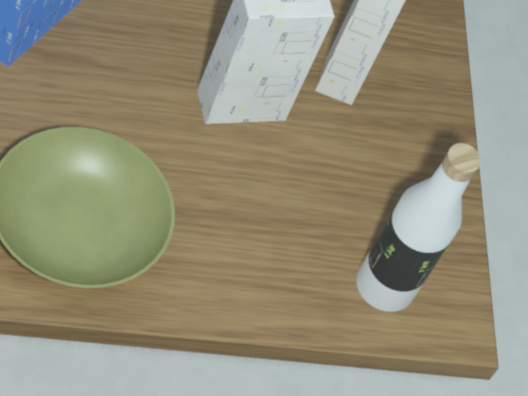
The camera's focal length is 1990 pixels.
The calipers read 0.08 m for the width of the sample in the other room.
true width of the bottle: 0.06 m
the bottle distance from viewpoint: 1.79 m
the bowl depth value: 1.86 m
